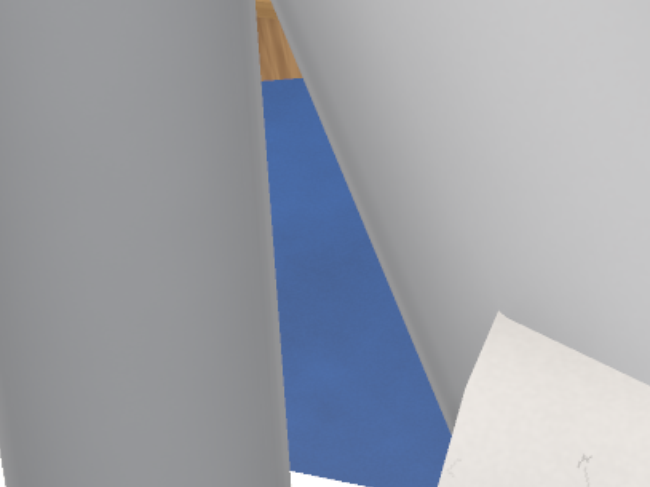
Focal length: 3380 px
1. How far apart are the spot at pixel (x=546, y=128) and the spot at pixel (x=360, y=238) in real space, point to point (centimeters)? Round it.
61cm
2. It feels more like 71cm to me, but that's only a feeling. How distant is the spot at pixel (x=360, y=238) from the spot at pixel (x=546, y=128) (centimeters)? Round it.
61cm
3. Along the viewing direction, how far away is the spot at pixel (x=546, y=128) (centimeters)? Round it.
32cm
